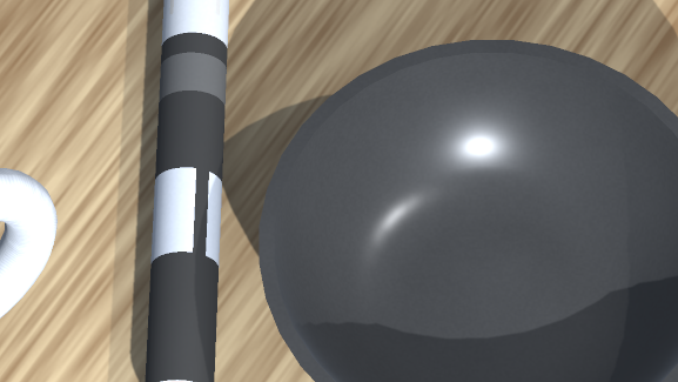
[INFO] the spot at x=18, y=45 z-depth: 79 cm
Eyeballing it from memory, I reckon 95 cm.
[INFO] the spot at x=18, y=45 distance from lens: 79 cm
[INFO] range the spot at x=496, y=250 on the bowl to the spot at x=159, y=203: 7 cm
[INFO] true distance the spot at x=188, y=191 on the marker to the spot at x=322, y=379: 6 cm
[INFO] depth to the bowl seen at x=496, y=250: 76 cm
